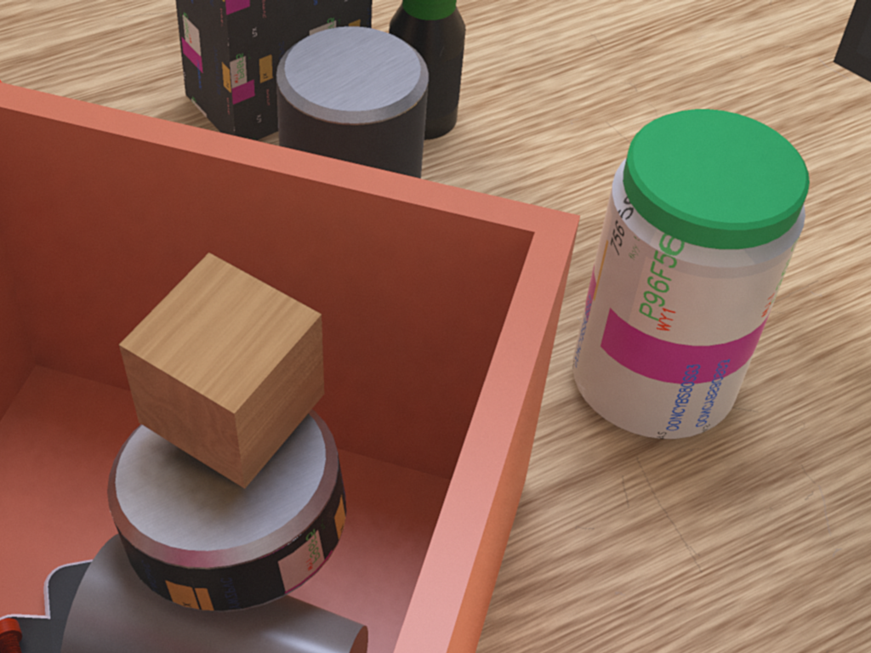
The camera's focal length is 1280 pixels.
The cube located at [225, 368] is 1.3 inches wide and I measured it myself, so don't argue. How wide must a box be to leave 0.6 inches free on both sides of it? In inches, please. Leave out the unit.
2.5
